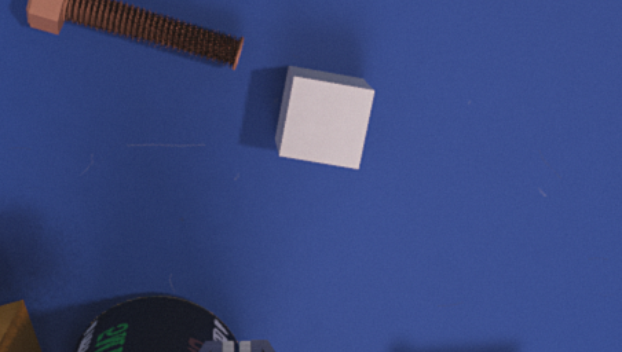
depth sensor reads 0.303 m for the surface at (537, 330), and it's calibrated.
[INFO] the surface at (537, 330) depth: 0.303 m.
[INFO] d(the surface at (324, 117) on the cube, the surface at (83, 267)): 0.086 m.
